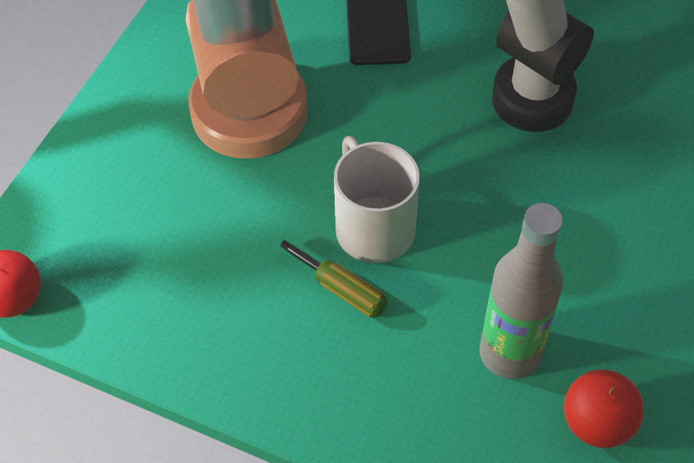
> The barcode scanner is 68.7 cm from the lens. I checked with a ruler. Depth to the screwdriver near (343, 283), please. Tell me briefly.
Close to 109.6 cm.
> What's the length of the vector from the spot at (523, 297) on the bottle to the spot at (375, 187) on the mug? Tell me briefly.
27.1 cm
